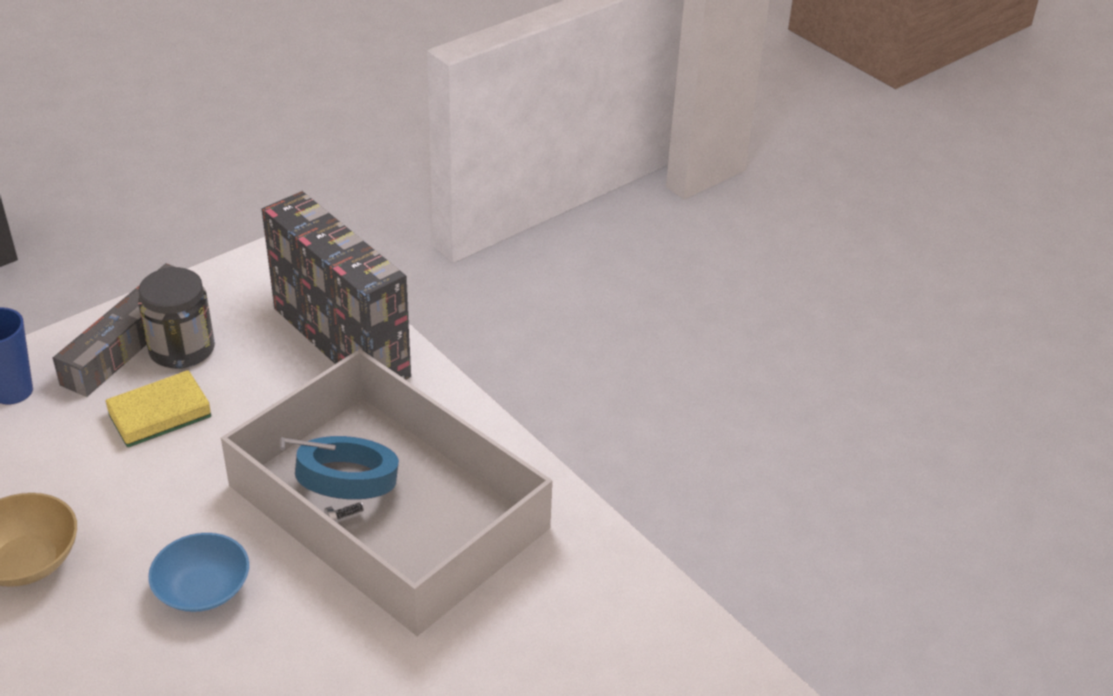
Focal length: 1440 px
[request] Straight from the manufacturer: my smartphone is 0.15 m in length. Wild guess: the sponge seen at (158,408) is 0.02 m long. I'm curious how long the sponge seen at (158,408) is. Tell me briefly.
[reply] The span of the sponge seen at (158,408) along its longest direction is 0.1 m.
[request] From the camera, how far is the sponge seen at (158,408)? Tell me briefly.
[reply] Relative to the camera, the sponge seen at (158,408) sits at a depth of 1.64 m.
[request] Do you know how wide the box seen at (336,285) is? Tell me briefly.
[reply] In reality, the box seen at (336,285) is 0.23 m wide.
